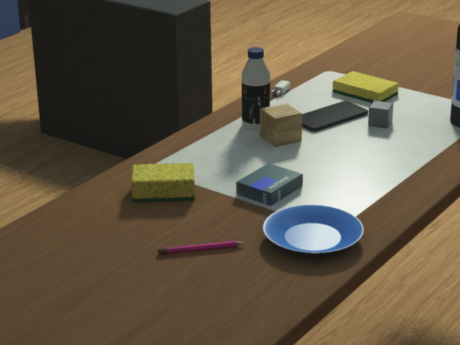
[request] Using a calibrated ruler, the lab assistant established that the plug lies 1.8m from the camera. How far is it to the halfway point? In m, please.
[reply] 0.9m.
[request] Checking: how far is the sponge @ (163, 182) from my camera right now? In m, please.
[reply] 1.5m.
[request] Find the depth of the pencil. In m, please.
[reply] 1.3m.
